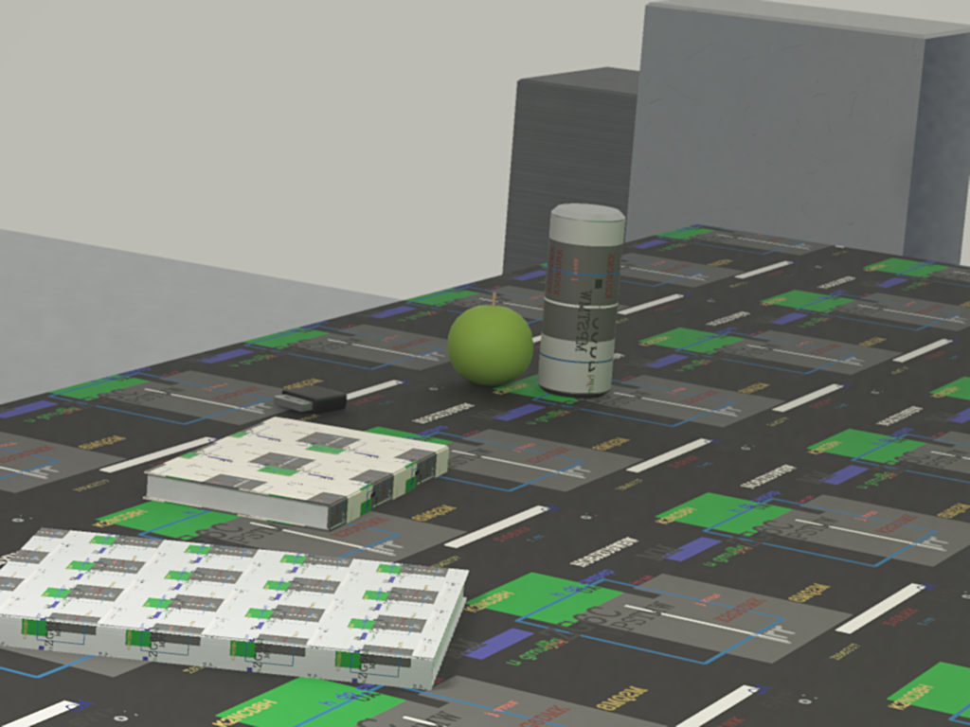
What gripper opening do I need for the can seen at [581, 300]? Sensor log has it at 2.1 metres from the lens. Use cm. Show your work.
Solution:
Depth ≈ 210.0 cm, as given
Edge pixels: (544, 298), (616, 304)
Size in the image = √((616 - 544)² + (304 - 298)²) = 72 px
Focal length ≈ 2980 px
Actual size = depth · size in the image / focal length = 210.0 · 72 / 2980 = 5.1 cm
